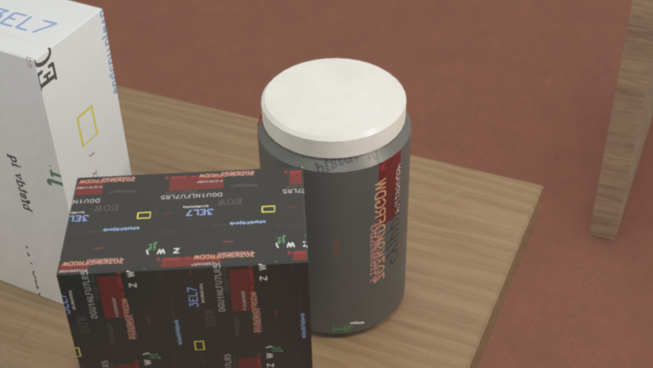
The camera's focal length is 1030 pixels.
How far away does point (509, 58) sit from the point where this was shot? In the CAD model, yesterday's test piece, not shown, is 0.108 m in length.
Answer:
Roughly 2.04 m.
